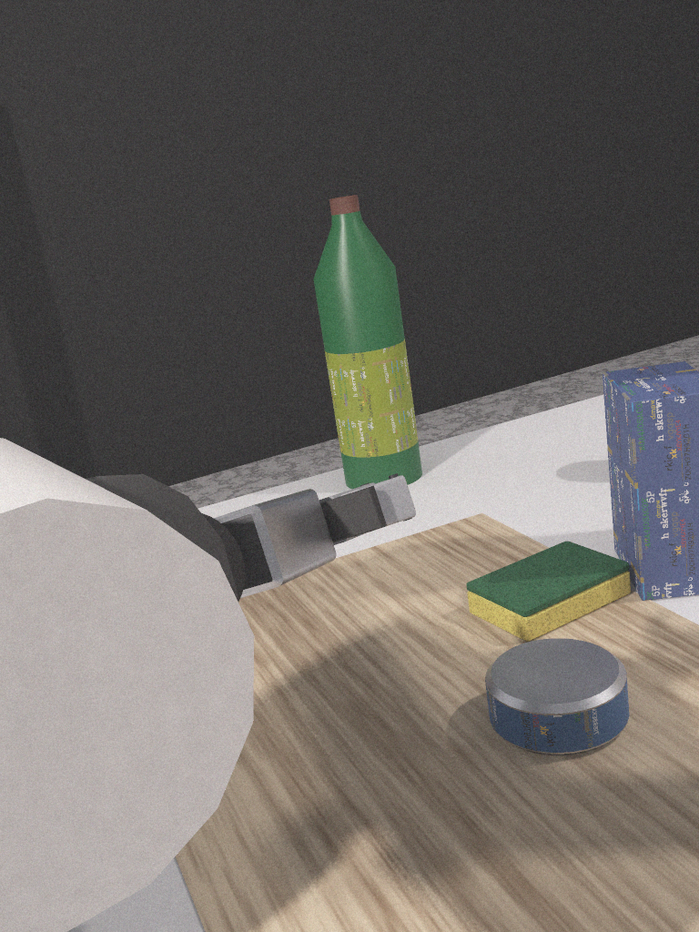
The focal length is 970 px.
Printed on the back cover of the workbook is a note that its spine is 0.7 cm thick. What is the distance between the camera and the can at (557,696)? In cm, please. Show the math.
Physical span ≈ 8.2 cm
Endpoints: (488, 701), (627, 692)
Span in the image = sqrt((627 - 488)^2 + (701 - 692)^2) = 139 px
Depth = focal length * physical span / span in the image = 970 * 8.2 / 139 = 57.2 cm
